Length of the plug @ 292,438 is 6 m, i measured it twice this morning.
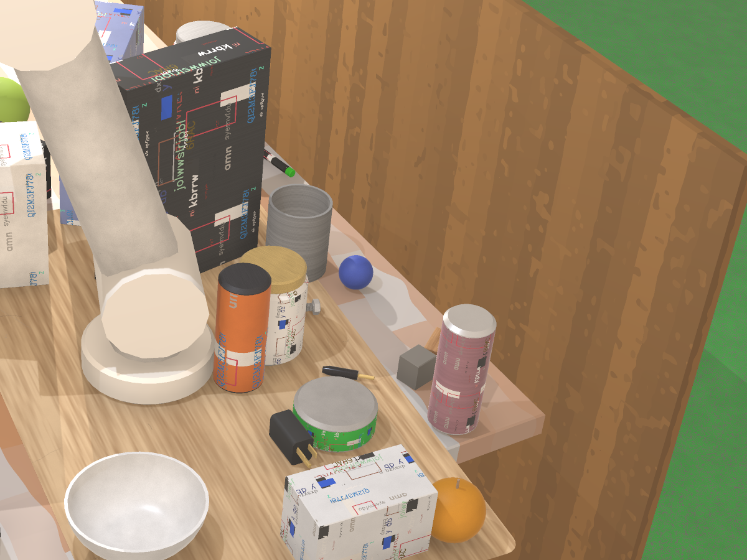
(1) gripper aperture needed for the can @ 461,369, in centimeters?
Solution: Close to 5 cm.
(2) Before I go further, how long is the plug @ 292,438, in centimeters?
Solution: I think there's been a mix-up: it looks like 6 cm, not 6 m.
